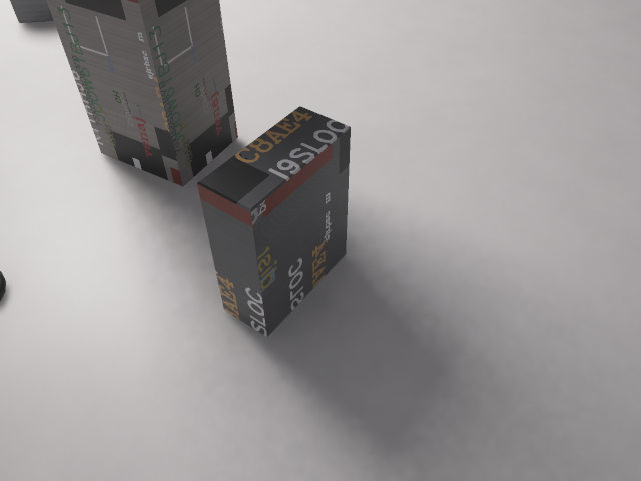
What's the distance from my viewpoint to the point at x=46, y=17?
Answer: roughly 52.9 cm
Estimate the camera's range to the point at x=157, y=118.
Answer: roughly 33.4 cm
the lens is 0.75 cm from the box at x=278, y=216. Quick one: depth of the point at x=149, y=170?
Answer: roughly 37.6 cm
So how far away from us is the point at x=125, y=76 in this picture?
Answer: roughly 32.3 cm
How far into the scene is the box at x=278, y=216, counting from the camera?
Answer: I think there's been a mix-up: it looks like 24.4 cm, not 0.75 cm.
